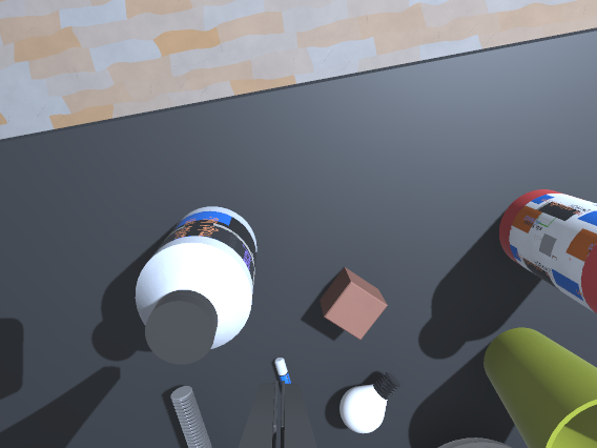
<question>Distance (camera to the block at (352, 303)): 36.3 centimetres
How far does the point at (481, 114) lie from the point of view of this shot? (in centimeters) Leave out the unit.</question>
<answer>36.9</answer>
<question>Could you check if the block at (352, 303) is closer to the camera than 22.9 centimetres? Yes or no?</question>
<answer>No.</answer>
